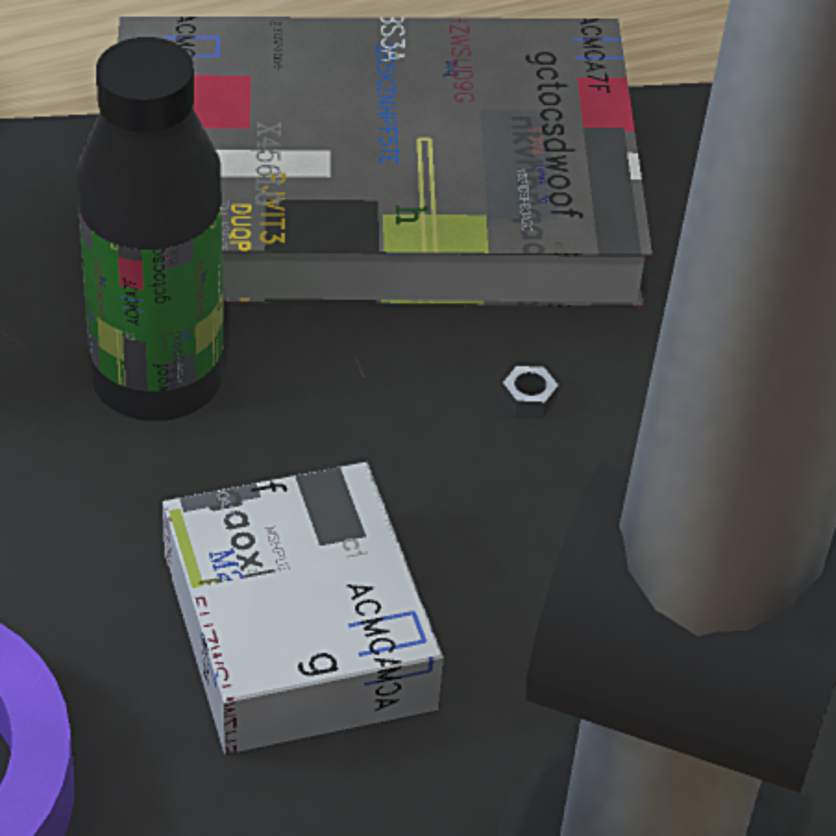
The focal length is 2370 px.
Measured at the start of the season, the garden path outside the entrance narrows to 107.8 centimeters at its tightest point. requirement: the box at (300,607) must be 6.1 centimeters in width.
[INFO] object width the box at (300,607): 7 centimeters
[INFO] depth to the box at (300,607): 71.6 centimeters
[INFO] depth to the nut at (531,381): 80.9 centimeters
